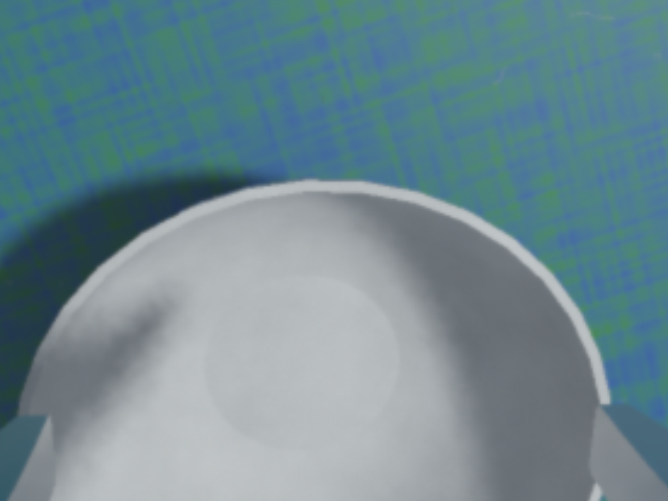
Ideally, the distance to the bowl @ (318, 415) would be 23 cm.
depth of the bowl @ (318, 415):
31 cm
